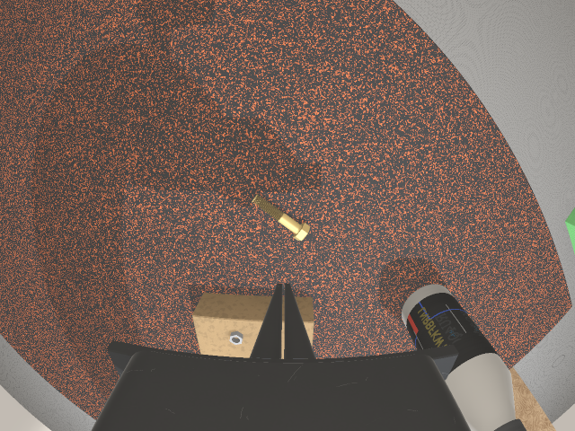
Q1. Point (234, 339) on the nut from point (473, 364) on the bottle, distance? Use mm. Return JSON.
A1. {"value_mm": 175}

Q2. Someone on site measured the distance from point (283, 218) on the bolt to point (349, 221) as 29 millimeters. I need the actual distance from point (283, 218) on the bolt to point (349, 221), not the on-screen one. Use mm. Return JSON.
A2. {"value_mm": 29}

